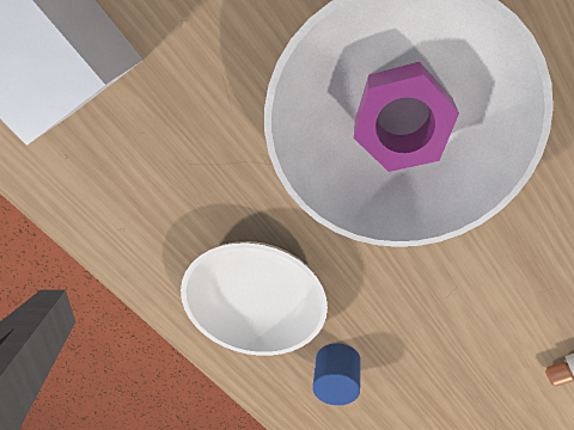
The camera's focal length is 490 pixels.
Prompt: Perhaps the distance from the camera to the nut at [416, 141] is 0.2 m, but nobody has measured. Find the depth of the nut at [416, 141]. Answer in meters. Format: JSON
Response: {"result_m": 0.214}

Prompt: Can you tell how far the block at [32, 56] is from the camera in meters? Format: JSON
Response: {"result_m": 0.195}

